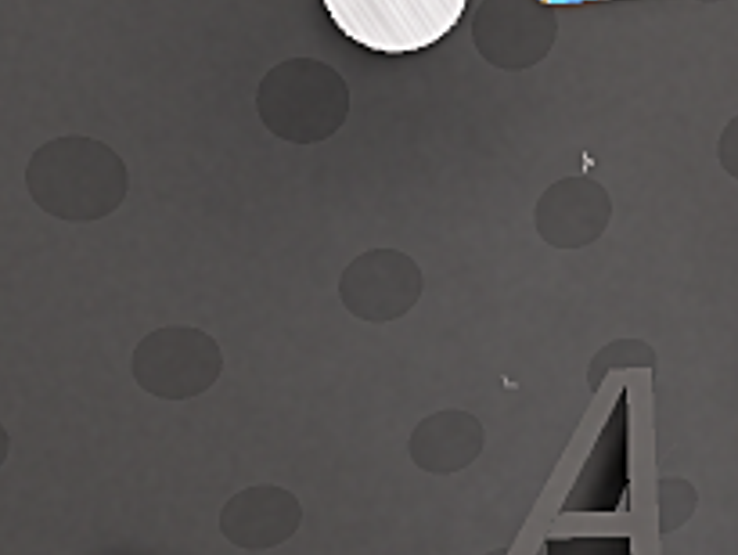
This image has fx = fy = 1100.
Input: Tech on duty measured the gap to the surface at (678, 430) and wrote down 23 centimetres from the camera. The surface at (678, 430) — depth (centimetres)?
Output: 23 centimetres.
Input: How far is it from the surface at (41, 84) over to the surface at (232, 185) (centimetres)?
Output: 3.3 centimetres.
